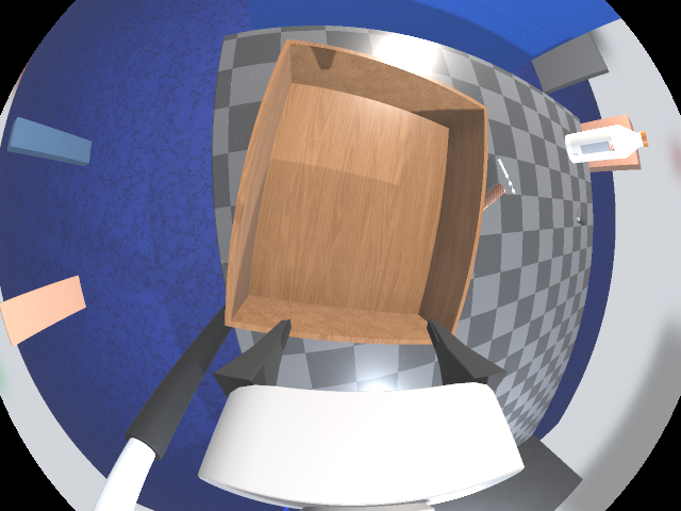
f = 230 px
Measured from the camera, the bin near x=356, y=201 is 23 cm away.
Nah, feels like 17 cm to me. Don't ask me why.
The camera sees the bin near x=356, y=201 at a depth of 23 cm.
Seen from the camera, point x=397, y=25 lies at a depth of 37 cm.
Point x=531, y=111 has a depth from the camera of 26 cm.
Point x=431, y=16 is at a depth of 31 cm.
